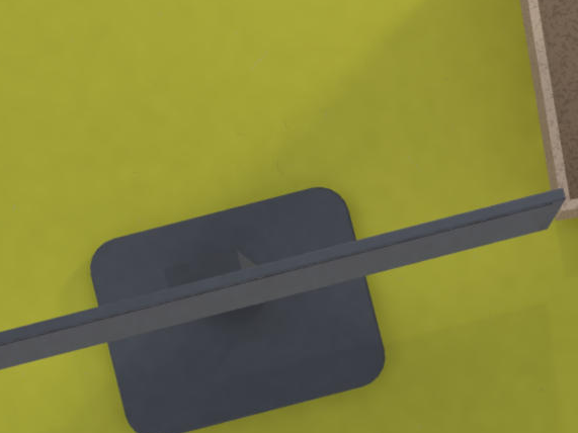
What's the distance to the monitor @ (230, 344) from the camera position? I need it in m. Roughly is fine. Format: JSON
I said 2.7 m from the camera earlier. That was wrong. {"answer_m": 2.3}
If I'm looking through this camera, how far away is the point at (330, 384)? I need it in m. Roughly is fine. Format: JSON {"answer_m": 2.3}
